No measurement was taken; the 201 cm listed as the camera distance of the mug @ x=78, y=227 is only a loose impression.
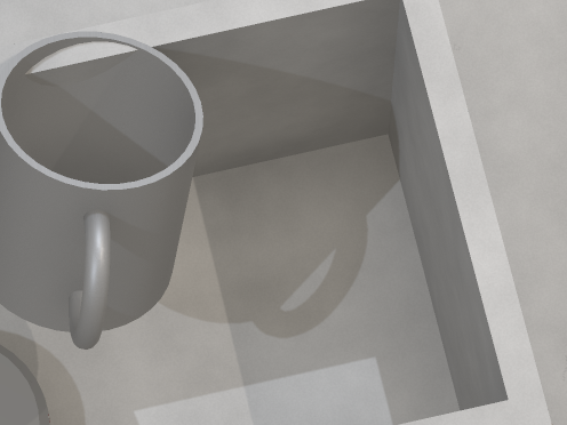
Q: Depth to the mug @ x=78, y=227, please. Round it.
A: ~172 cm.
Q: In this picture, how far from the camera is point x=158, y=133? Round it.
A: ~178 cm.
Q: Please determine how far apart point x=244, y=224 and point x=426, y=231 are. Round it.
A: ~9 cm.
